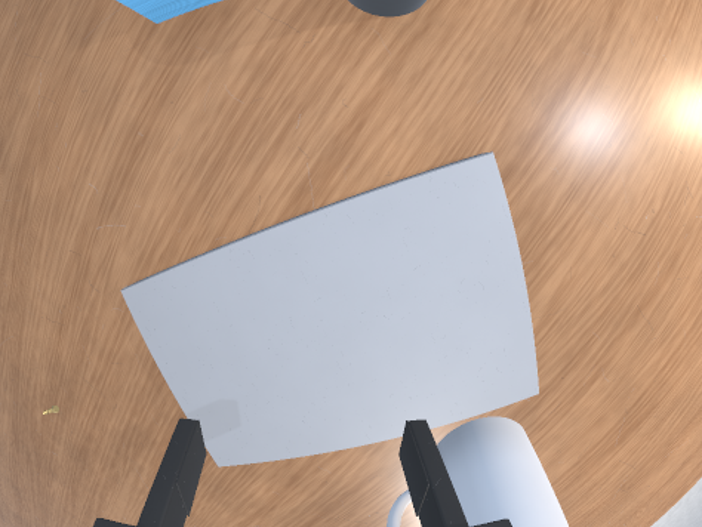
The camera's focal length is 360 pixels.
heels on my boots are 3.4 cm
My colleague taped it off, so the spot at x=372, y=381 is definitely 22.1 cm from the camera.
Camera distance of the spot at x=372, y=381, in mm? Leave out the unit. 221
